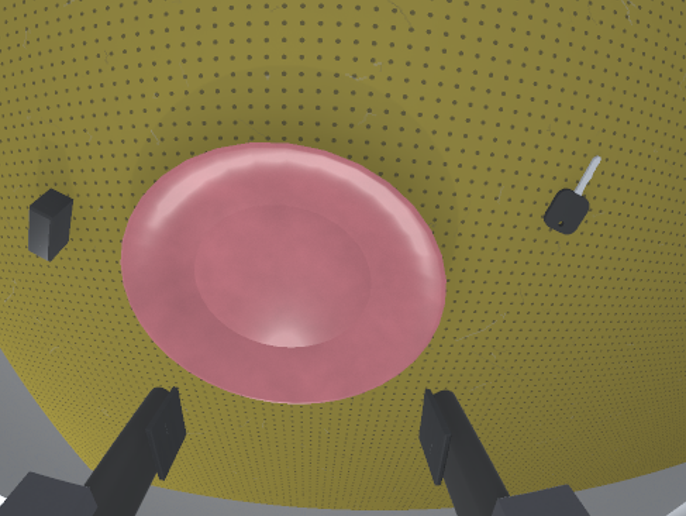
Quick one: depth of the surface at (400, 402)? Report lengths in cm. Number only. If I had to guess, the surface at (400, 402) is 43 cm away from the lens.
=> 32.6
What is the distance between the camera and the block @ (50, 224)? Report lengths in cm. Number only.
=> 19.7
